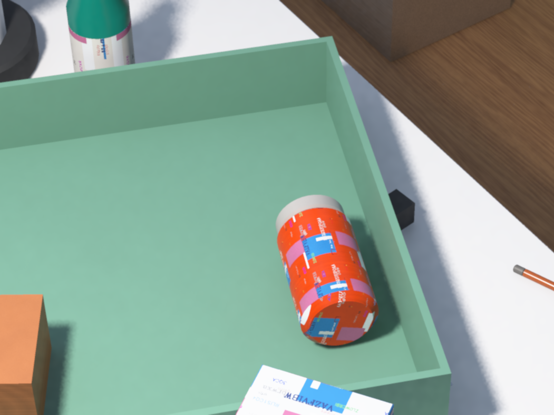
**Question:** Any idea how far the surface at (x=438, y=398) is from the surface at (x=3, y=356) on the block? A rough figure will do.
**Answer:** roughly 0.3m

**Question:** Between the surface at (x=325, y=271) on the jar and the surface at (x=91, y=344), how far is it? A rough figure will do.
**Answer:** roughly 0.2m

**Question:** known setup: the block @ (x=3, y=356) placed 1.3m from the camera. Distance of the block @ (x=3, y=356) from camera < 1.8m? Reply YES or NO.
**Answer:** YES

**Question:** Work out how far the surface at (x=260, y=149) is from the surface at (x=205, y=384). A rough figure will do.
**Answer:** roughly 0.3m

